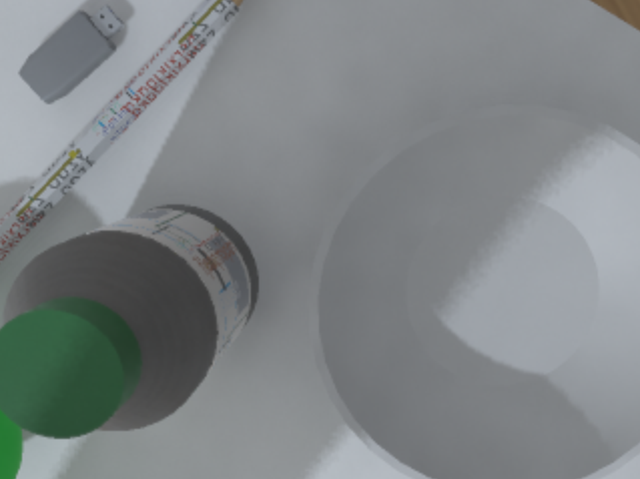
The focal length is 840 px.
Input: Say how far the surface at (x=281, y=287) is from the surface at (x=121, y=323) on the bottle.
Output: Roughly 9.9 cm.
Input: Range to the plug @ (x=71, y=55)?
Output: It's roughly 28.4 cm from the lens.
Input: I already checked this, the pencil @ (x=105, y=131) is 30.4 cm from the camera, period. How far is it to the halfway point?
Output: It works out to 15.2 cm.
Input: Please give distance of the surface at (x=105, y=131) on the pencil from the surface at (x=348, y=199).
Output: 9 cm
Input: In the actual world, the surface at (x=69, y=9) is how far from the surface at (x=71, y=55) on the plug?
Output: 1.7 cm
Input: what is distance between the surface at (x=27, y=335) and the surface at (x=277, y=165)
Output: 12.5 cm
